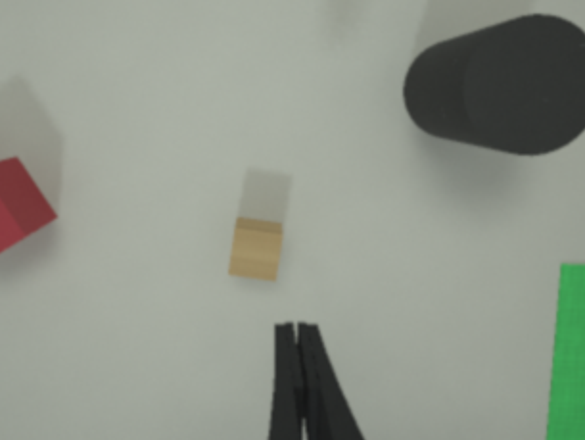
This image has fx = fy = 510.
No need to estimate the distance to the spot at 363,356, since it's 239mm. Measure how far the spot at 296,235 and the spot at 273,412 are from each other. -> about 127mm
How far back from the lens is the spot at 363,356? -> 239mm
